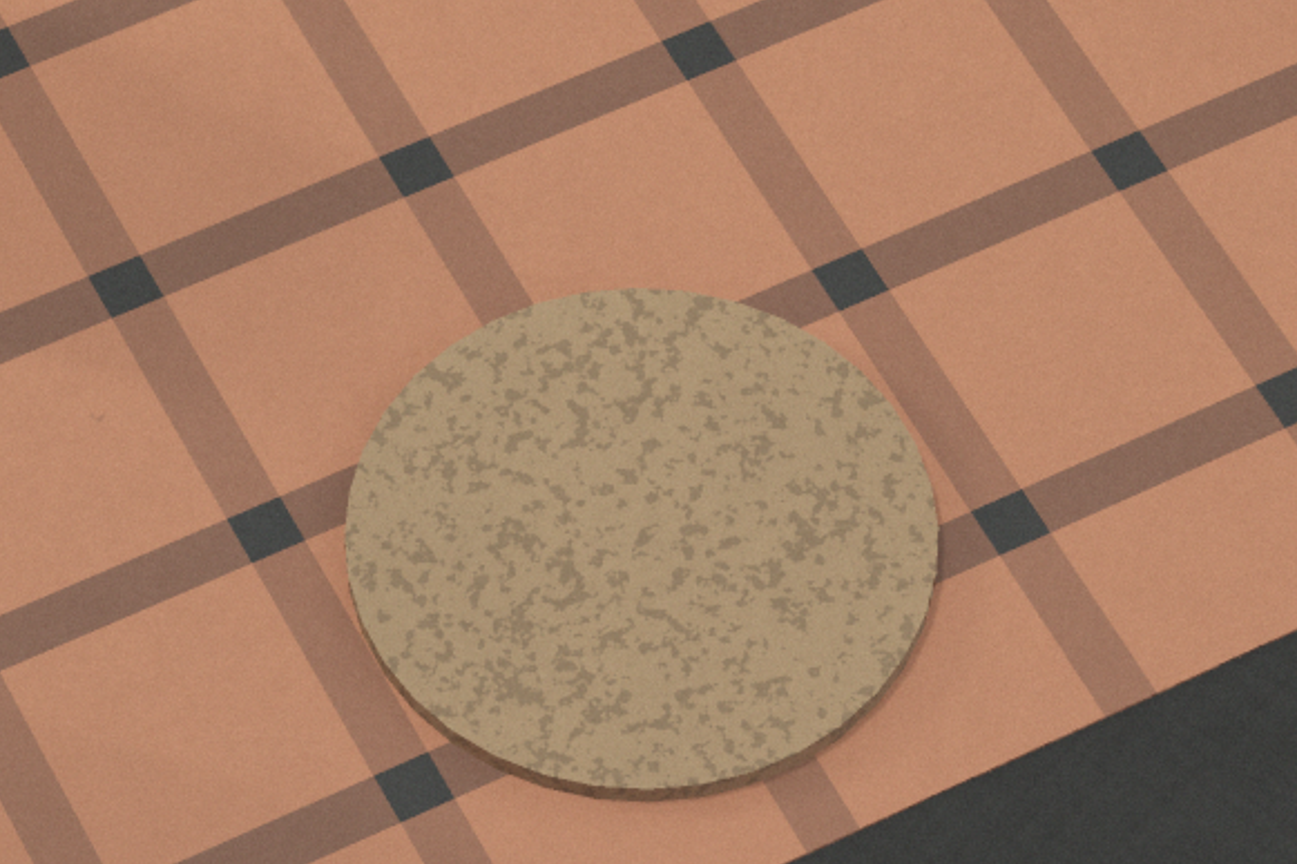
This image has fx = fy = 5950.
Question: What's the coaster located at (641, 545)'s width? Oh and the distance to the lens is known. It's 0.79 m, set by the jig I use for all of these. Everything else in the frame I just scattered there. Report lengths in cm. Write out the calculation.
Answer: Depth = 79.0 cm (your figure)
Opposite edges: (347, 544), (936, 544)
Span in pixels = 936 - 347 = 589 px
Physical span = depth * span in pixels / focal length = 79.0 * 589 / 5950 = 7.8 cm
